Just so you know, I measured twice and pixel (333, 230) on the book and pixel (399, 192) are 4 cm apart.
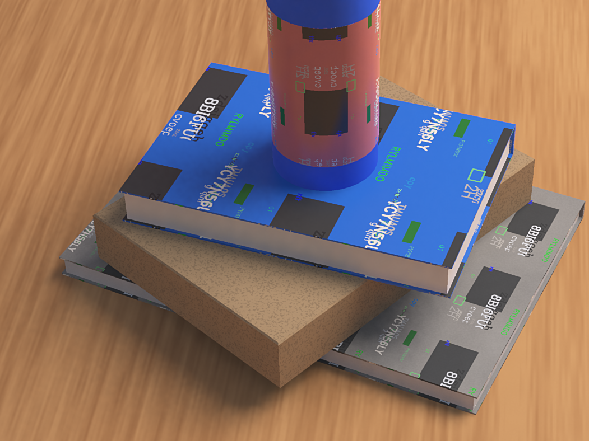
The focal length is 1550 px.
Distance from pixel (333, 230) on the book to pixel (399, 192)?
I'll go with the given 4 cm.
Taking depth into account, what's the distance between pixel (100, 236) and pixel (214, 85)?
It comes to 10 cm.
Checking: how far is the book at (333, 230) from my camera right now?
Depth: 70 cm.
